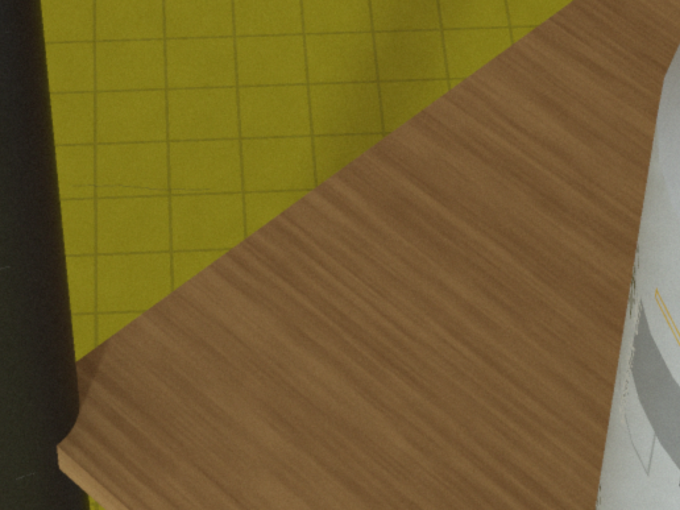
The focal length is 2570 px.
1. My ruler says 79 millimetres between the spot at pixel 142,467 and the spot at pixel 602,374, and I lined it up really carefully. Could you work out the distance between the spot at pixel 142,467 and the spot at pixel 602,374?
I'll go with the given 79 millimetres.
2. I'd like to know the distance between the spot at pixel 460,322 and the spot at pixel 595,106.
It comes to 58 millimetres.
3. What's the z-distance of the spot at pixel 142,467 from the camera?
The depth is 422 millimetres.
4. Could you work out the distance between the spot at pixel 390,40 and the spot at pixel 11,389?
It comes to 404 millimetres.
